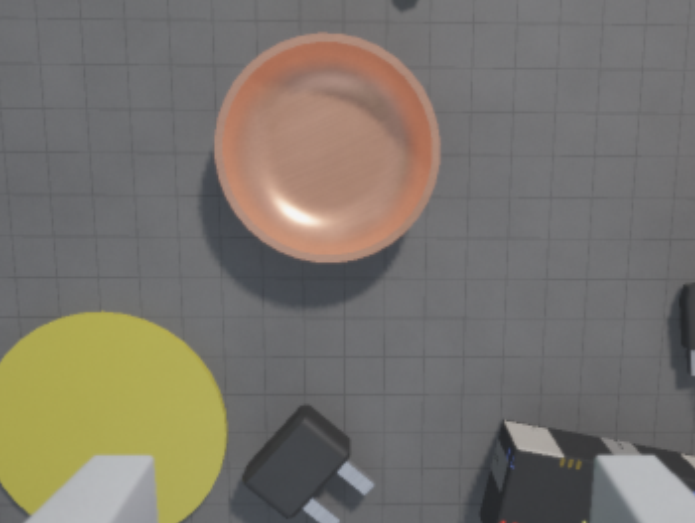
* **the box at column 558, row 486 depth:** 27 cm
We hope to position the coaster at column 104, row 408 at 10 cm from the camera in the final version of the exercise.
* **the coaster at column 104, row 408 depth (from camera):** 30 cm
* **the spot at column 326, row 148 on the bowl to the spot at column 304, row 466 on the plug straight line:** 13 cm
